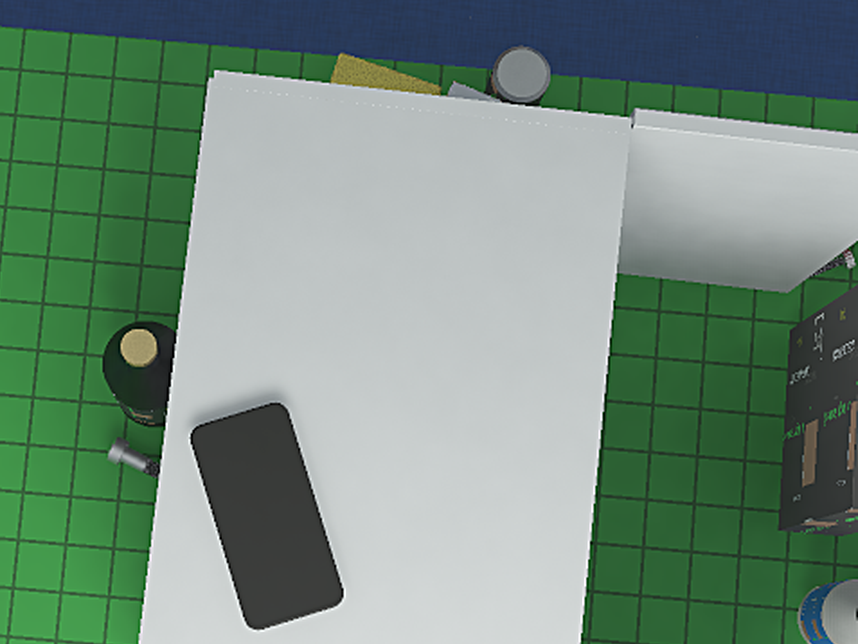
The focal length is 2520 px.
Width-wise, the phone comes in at 0.07 m.
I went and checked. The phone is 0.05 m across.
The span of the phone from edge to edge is 0.05 m.
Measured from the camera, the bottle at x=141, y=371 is 1.53 m away.
